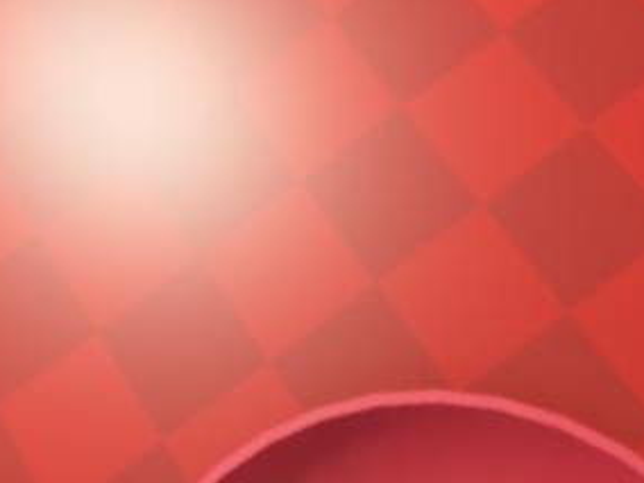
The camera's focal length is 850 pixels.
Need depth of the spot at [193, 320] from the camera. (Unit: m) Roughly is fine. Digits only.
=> 0.28
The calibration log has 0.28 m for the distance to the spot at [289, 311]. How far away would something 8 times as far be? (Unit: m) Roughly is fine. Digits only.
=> 2.24
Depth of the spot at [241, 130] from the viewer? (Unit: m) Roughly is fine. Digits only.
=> 0.29
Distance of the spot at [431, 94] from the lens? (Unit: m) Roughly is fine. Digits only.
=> 0.28
